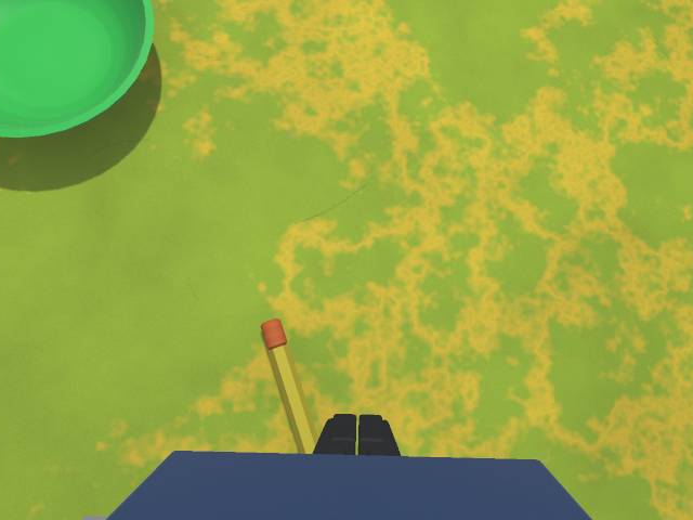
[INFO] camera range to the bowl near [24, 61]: 210 millimeters
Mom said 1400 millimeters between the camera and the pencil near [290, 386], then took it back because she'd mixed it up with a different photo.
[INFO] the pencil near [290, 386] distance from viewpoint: 191 millimeters
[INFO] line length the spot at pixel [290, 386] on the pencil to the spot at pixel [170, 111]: 126 millimeters
